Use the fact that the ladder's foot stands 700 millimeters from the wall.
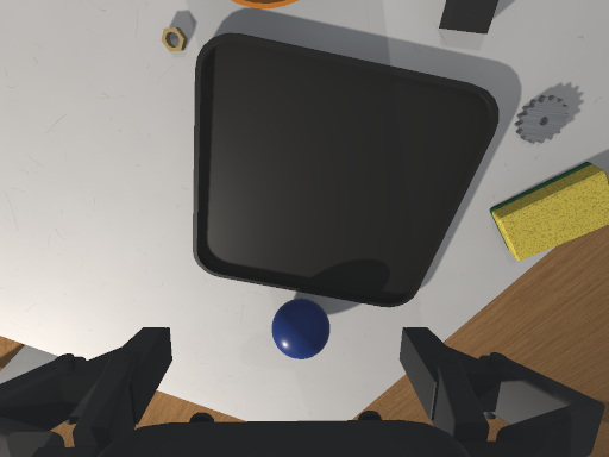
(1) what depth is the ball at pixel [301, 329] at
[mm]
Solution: Around 359 millimeters.
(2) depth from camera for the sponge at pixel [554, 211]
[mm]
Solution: Somewhere near 306 millimeters.
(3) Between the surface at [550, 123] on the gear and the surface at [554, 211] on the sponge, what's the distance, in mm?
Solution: Just about 78 millimeters.
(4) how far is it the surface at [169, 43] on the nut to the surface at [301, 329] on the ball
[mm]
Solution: roughly 287 millimeters
